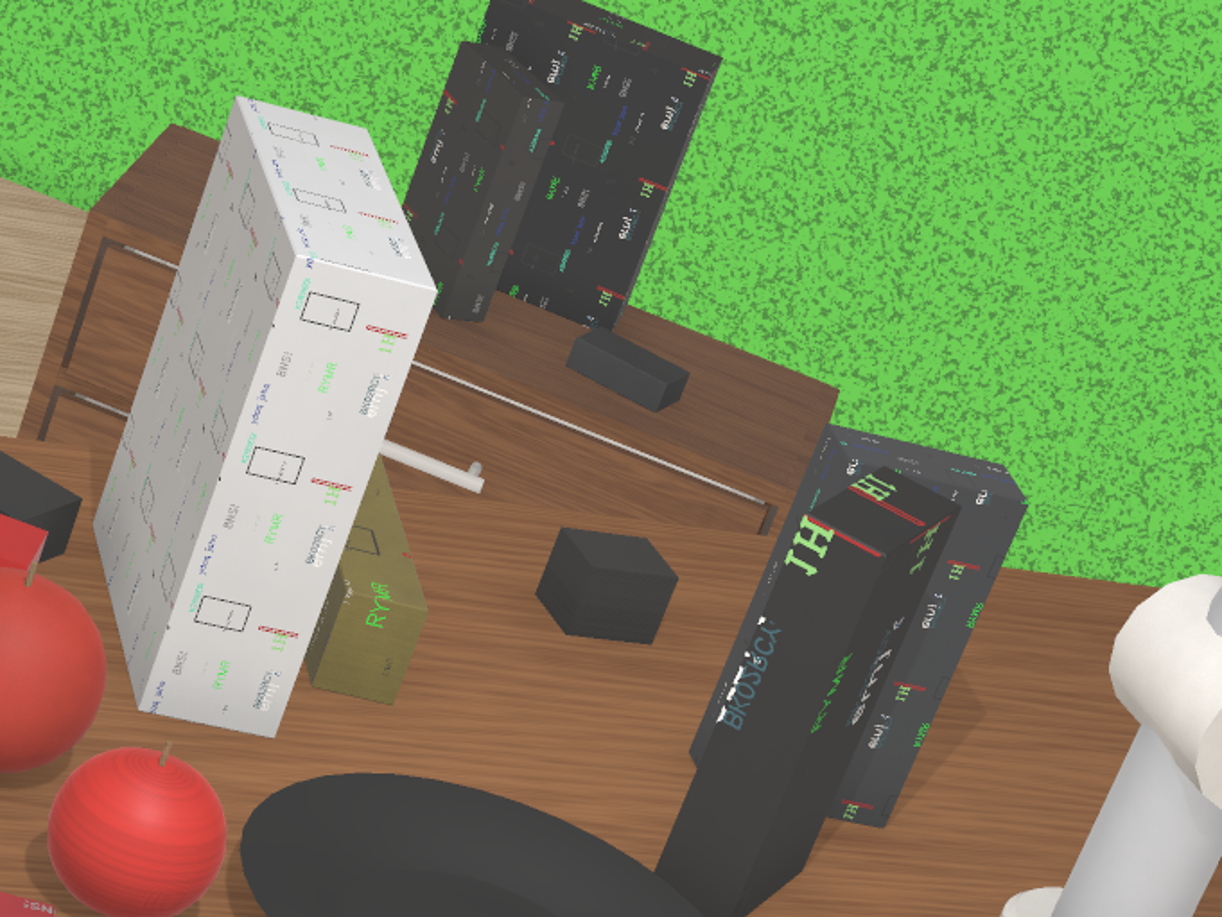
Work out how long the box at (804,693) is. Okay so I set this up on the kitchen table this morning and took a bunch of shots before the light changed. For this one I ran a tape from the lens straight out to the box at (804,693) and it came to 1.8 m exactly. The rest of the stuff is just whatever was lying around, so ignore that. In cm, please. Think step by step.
Depth = 180.0 cm (your figure)
Edges: (705, 916), (898, 474)
Span in pixels = √((898 − 705)² + (916 − 474)²) = 482 px
Focal length ≈ 4230 px
Physical span = depth × span in pixels / focal length = 180.0 × 482 / 4230 = 20.5 cm
